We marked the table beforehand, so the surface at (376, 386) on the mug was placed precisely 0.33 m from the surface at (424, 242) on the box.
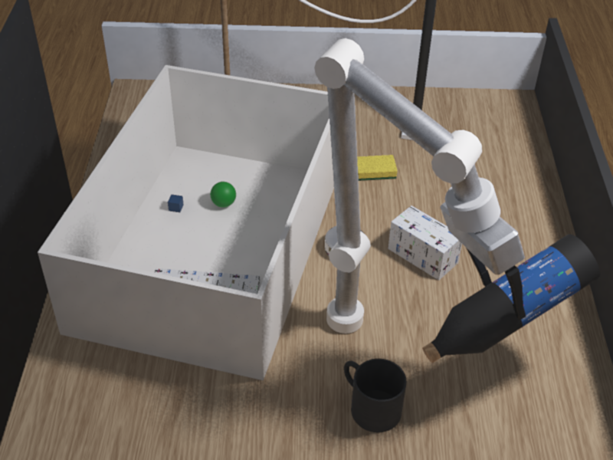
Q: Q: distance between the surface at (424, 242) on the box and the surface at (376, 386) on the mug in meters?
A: 0.33
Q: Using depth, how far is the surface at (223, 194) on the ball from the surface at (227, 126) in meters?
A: 0.19
